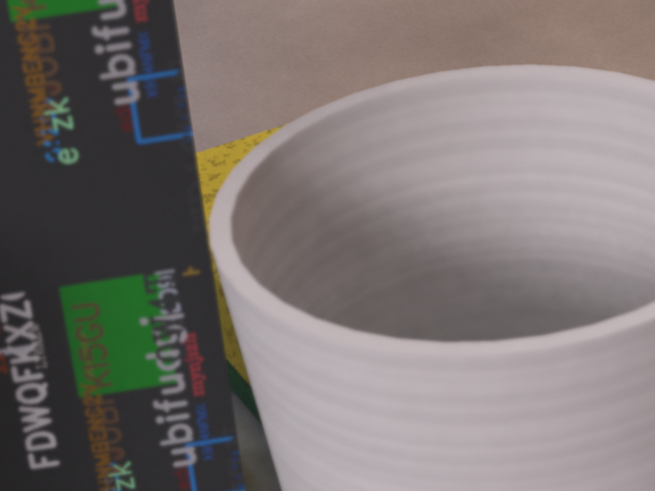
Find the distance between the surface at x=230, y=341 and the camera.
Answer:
531 millimetres
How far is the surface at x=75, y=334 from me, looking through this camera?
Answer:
426 millimetres
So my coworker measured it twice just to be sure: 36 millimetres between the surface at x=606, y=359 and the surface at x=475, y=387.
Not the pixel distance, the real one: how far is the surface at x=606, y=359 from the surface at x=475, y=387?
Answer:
36 millimetres
